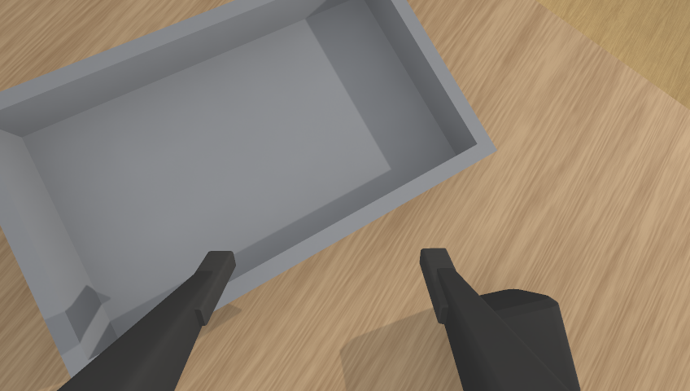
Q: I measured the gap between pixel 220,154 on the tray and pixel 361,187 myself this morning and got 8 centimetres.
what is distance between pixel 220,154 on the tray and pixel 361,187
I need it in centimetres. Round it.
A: It comes to 8 centimetres.
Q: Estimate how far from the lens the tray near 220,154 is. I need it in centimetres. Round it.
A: The camera is 17 centimetres from the tray near 220,154.
